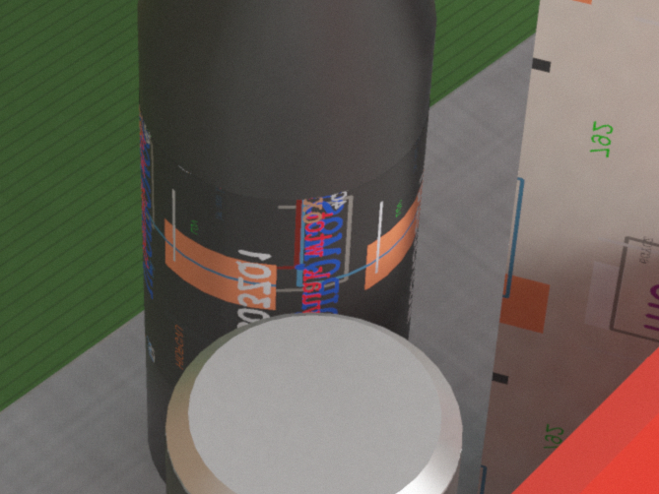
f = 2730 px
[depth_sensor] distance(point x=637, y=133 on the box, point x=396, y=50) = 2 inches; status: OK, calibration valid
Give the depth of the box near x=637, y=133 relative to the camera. 21 inches.
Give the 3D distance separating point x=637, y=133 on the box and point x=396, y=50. 2 inches.
